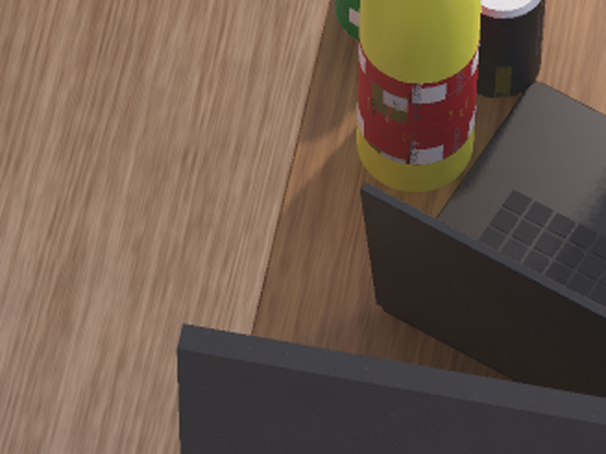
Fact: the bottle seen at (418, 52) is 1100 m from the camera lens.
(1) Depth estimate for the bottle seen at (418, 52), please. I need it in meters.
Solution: About 4.02 m, going by the photo. Is 1100 m a typo?
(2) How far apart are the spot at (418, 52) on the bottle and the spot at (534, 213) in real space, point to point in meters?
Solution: About 0.21 m.
